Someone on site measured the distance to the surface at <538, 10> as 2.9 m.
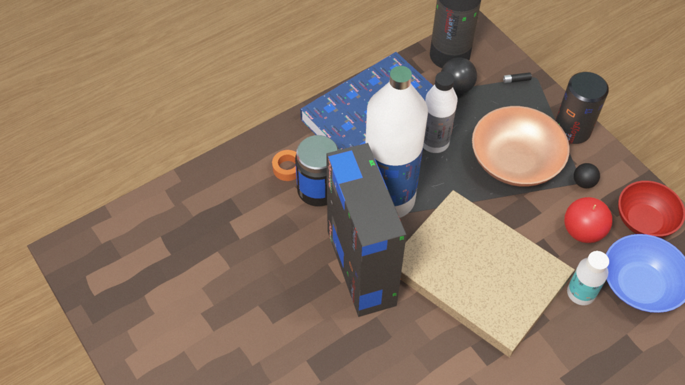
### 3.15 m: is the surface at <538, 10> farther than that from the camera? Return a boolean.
False

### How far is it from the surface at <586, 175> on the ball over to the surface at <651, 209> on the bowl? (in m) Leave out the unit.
0.12

